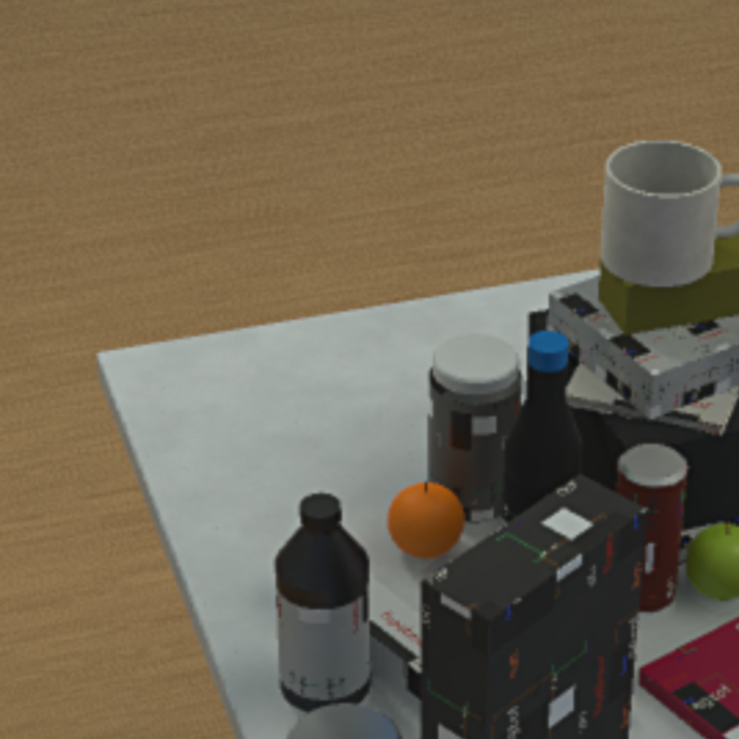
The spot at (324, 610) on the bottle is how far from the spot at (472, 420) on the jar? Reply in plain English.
The Euclidean distance from the spot at (472, 420) on the jar to the spot at (324, 610) on the bottle measures 0.26 meters.
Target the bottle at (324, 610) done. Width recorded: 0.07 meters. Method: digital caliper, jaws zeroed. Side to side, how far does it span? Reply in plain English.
Measured across, the bottle at (324, 610) comes to 0.07 meters.
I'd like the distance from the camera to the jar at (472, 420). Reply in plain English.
The jar at (472, 420) is at a depth of 1.98 meters.
